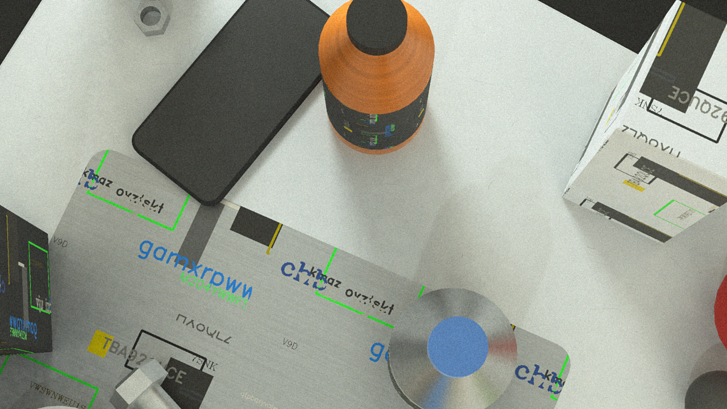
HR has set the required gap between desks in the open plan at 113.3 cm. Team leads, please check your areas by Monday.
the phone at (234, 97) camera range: 80.9 cm
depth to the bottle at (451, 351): 65.4 cm
